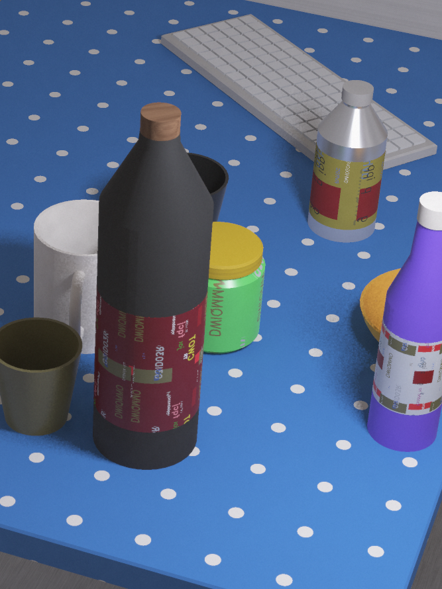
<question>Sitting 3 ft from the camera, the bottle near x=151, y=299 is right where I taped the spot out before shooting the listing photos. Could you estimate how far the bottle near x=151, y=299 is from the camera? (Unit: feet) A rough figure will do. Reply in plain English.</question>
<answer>The scene depth at the bottle near x=151, y=299 is 3 ft.</answer>
